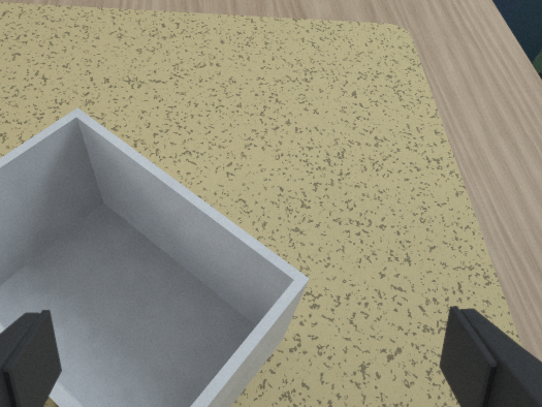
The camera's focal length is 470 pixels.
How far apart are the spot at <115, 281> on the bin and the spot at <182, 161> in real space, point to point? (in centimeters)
9.3 cm

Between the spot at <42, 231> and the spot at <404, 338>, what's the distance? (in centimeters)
20.5 cm

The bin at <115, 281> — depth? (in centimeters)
25.5 cm

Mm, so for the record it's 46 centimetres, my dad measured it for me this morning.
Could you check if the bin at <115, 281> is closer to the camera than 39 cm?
no

